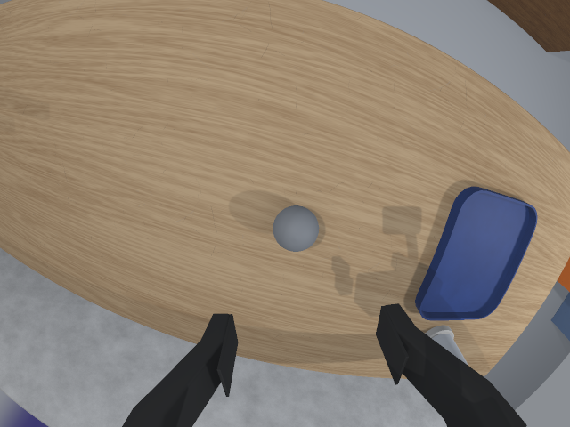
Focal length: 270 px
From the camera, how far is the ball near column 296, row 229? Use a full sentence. Along the camera's viewing axis, the ball near column 296, row 229 is 355 millimetres out.
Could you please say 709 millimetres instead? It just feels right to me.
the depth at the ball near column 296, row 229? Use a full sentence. The depth of the ball near column 296, row 229 is 355 millimetres.
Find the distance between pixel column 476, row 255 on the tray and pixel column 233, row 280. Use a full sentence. Pixel column 476, row 255 on the tray and pixel column 233, row 280 are 471 millimetres apart.
